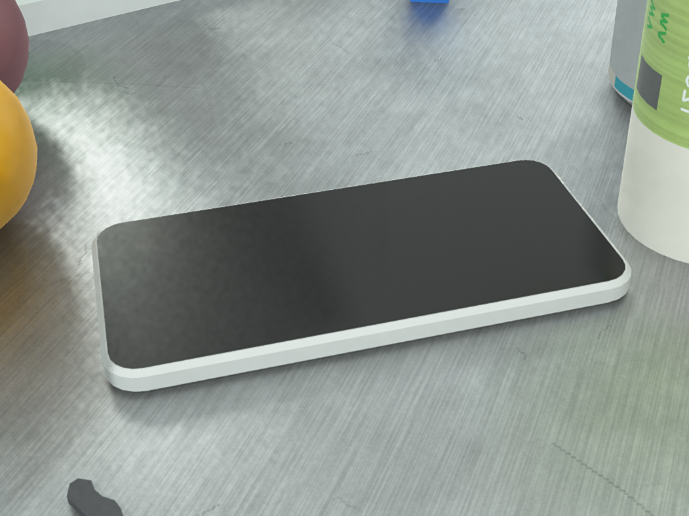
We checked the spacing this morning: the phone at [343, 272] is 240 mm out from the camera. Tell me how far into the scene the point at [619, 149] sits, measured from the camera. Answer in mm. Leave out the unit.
293
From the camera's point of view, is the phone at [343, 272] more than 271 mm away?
No
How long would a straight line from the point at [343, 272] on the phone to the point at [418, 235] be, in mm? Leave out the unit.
23
